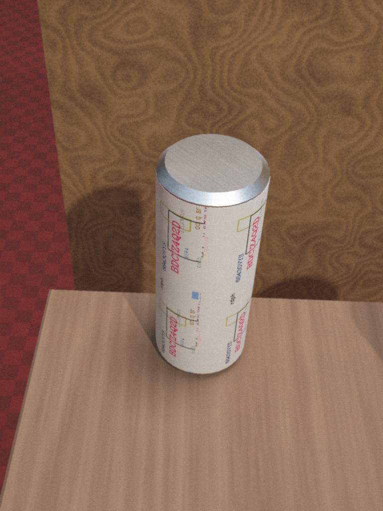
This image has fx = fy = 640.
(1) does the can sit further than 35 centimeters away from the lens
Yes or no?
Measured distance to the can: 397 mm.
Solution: Yes
